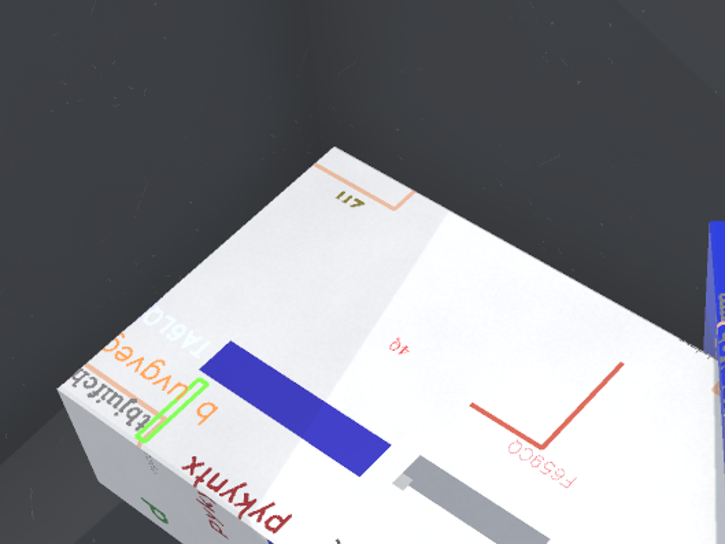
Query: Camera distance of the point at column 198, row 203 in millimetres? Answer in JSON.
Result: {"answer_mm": 546}
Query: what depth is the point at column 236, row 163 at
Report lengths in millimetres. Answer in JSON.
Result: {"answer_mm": 554}
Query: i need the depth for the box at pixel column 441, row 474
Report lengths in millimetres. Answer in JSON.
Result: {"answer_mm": 378}
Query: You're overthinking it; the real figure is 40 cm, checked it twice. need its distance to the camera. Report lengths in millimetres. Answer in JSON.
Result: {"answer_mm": 400}
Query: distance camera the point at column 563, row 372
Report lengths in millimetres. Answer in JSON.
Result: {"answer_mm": 413}
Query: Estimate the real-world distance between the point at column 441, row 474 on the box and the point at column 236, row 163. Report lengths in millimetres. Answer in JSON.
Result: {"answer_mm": 208}
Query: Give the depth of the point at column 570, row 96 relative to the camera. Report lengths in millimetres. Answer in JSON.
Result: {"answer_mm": 530}
